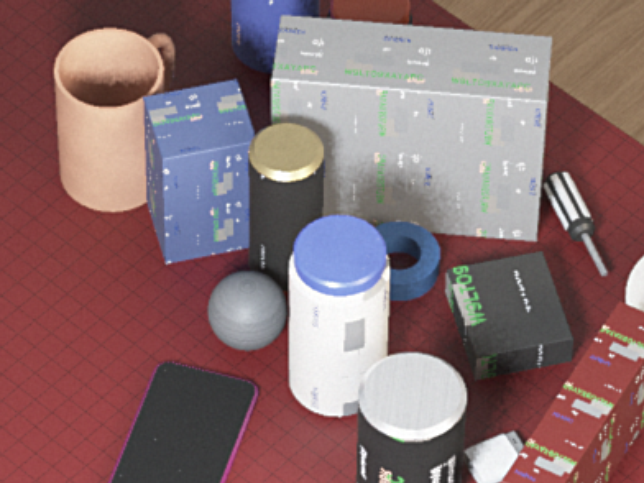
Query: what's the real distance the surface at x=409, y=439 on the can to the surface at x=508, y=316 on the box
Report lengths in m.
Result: around 0.2 m
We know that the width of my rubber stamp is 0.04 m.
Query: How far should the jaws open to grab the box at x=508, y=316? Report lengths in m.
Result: around 0.08 m
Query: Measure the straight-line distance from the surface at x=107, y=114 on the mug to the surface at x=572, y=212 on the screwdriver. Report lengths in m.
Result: around 0.35 m
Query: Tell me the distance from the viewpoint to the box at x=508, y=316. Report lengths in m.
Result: around 3.32 m
